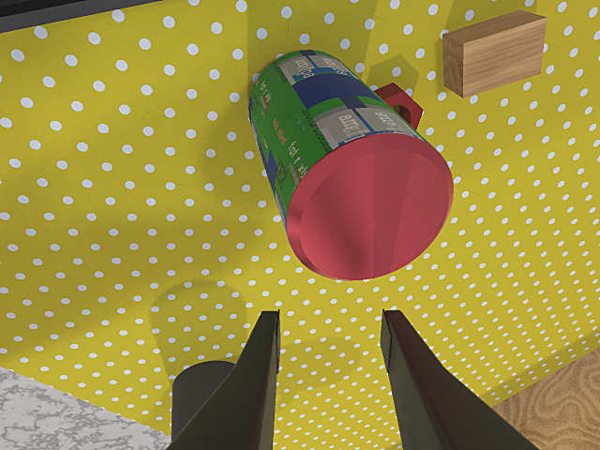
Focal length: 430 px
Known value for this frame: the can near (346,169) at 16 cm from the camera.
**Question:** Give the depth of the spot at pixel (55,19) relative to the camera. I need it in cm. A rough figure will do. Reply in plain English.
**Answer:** The depth is 19 cm.

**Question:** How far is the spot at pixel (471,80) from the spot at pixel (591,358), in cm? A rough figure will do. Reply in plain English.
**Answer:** I get 52 cm.

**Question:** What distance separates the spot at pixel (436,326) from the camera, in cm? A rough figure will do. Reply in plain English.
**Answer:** That's 46 cm.

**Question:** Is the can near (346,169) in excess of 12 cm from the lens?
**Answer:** yes

